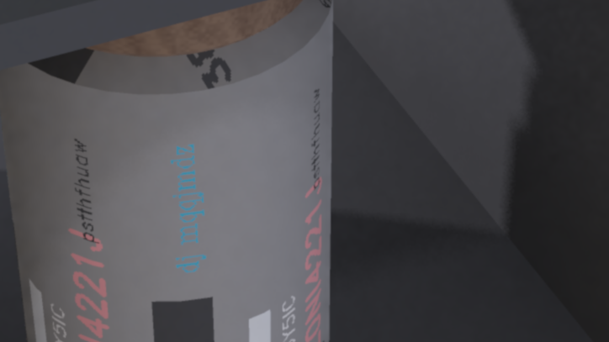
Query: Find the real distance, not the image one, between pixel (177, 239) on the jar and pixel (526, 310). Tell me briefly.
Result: Straight-line distance, pixel (177, 239) on the jar to pixel (526, 310): 12 cm.
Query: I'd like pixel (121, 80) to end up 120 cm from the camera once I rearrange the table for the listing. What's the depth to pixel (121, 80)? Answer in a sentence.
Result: In camera coordinates, pixel (121, 80) has a depth of 38 cm.
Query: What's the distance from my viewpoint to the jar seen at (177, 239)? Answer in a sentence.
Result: The jar seen at (177, 239) sits 40 cm from the camera.
